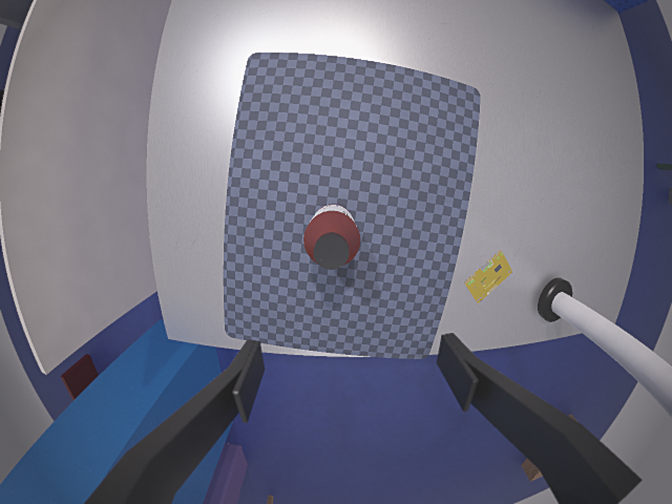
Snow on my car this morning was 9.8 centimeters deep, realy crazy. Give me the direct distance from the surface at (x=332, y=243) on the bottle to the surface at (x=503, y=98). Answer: Around 38 centimeters.
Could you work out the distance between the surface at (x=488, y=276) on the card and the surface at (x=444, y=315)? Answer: ~10 centimeters
